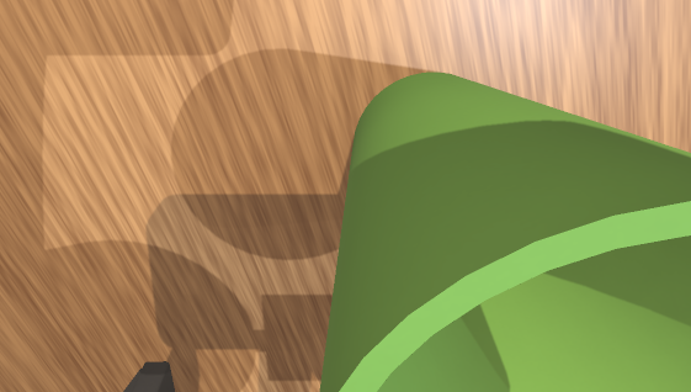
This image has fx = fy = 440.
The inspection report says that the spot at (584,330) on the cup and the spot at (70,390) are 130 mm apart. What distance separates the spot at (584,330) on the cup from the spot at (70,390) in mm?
130 mm
